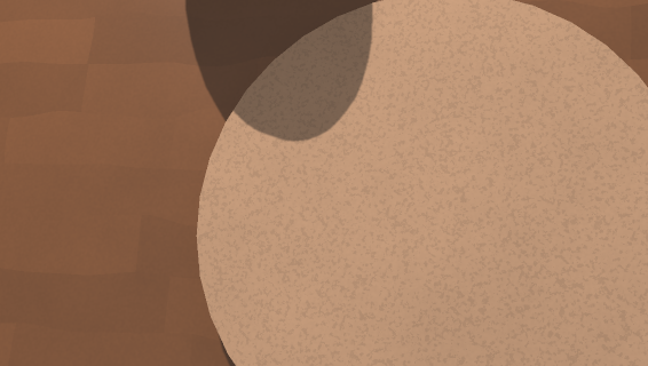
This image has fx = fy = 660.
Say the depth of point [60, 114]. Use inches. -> 6.3 inches.
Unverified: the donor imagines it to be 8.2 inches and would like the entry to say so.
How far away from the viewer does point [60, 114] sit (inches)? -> 6.3 inches.
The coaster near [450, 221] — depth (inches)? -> 5.1 inches.
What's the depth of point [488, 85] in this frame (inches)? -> 5.4 inches.
